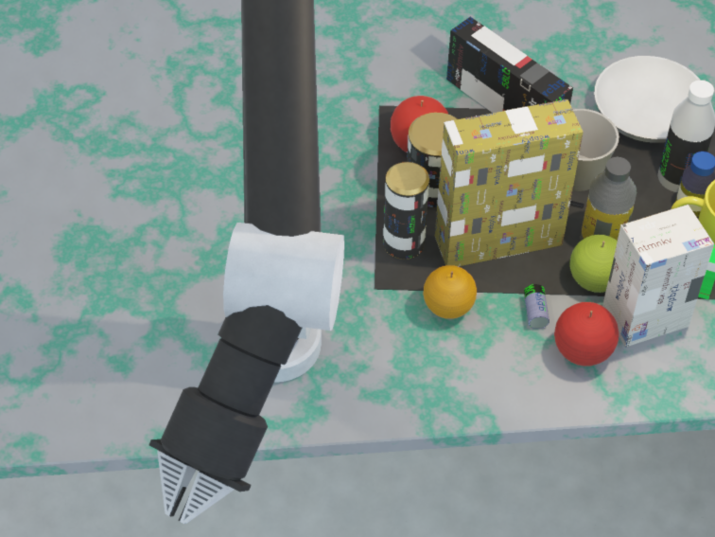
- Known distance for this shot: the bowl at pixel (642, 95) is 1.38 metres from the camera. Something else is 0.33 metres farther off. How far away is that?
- 1.71 metres.
